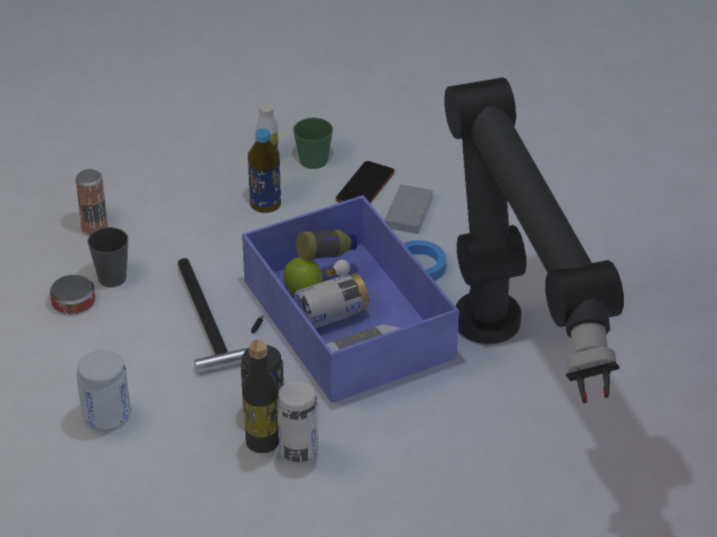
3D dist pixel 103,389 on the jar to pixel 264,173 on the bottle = 0.67 metres.
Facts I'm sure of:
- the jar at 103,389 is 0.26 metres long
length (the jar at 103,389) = 0.26 metres.
